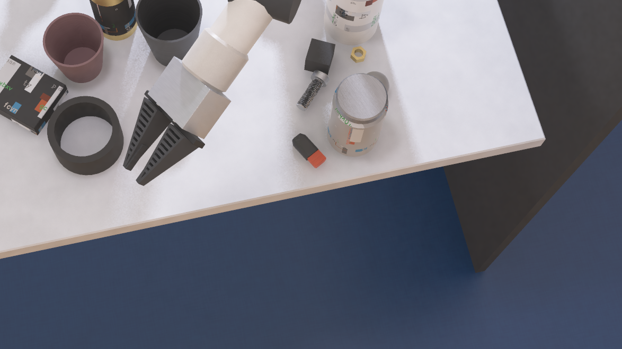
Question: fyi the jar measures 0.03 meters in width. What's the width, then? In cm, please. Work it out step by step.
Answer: Physical span = 3.0 cm (as stated)
So the width is 3.0 cm.
